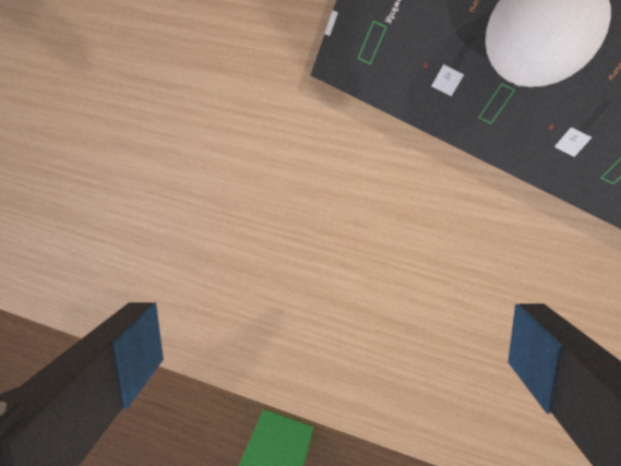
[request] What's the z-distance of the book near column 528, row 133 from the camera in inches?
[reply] 7.3 inches
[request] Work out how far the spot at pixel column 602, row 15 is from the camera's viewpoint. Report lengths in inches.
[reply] 5 inches
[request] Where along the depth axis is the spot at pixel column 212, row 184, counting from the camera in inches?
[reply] 11.1 inches
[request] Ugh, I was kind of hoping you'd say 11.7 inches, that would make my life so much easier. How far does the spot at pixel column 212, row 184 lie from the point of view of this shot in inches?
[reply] 11.1 inches
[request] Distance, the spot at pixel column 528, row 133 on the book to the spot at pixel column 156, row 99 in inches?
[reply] 9.2 inches
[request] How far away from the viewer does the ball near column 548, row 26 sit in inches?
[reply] 5 inches
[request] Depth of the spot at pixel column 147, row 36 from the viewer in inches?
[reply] 9.2 inches
